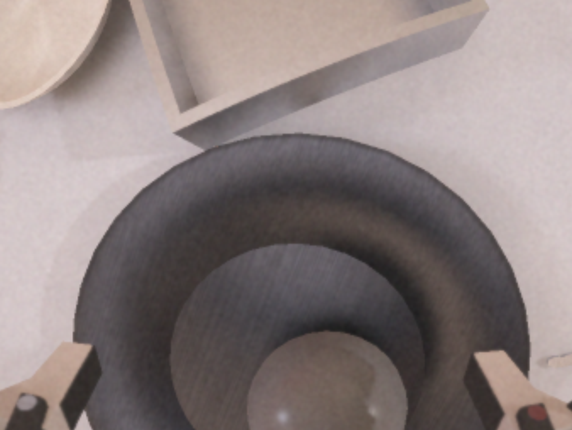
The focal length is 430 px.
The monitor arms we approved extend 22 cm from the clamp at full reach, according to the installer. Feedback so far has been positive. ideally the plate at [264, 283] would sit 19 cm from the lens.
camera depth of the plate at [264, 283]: 16.7 cm
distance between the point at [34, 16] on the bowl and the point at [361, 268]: 20.2 cm
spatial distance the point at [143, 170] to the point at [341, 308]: 10 cm
